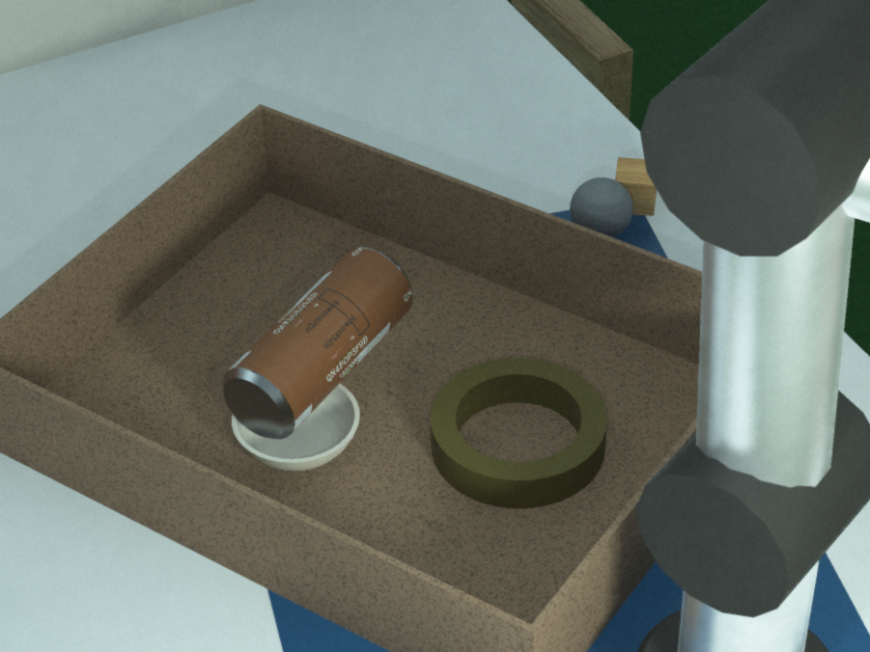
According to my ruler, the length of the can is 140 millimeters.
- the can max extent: 140 millimeters
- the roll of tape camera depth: 1177 millimeters
